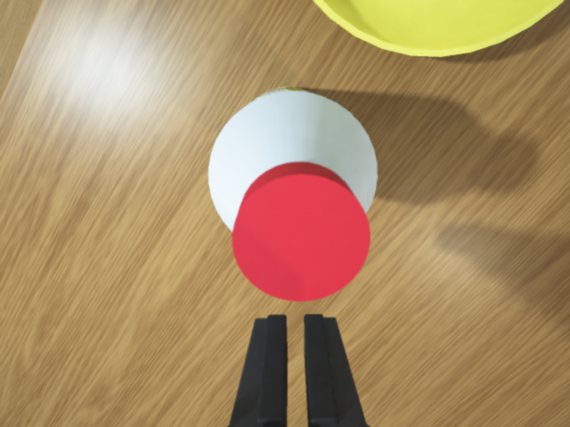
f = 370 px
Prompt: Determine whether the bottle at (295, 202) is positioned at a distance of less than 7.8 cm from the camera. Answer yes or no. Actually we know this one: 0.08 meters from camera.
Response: no

